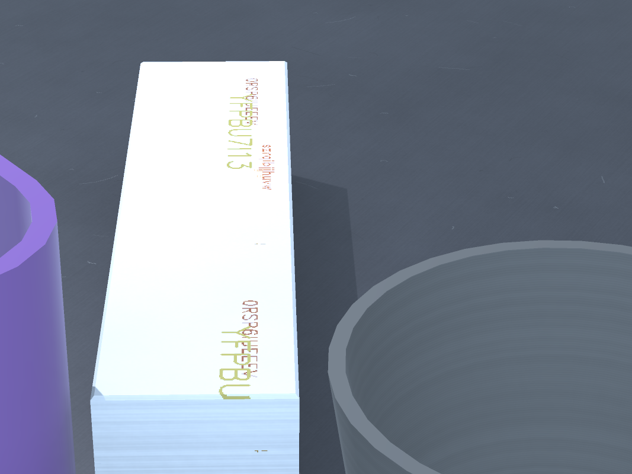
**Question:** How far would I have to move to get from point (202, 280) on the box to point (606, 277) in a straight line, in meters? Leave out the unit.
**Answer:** 0.115

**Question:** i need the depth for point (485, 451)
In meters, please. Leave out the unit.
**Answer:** 0.349

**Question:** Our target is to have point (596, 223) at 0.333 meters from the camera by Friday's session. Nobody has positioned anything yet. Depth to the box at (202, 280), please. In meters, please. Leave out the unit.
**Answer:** 0.418

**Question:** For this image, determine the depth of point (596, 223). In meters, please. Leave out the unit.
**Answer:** 0.526

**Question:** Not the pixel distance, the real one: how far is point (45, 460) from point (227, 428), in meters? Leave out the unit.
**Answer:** 0.04

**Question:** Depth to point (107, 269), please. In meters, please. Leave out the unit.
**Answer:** 0.5

